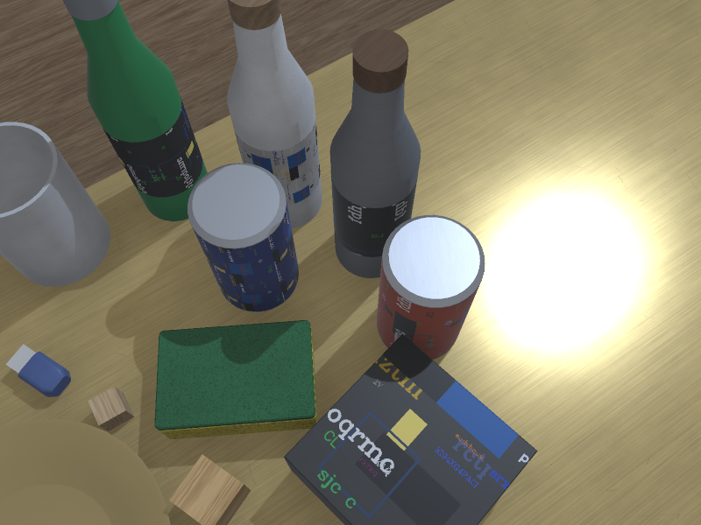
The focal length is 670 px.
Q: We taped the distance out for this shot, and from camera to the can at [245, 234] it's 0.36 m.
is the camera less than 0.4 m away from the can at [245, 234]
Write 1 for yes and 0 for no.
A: 1
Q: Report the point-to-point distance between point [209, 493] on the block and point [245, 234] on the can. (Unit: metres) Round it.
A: 0.15 m
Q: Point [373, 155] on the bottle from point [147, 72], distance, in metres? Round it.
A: 0.13 m
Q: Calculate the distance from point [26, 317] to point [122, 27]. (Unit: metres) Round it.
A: 0.22 m
